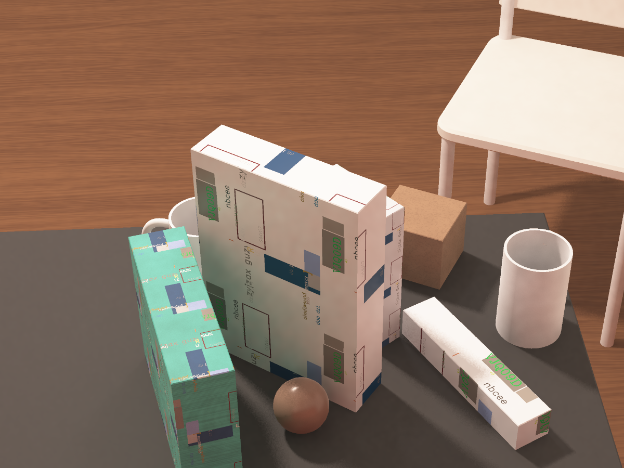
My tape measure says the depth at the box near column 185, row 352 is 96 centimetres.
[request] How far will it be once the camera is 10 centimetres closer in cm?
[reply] 86 centimetres
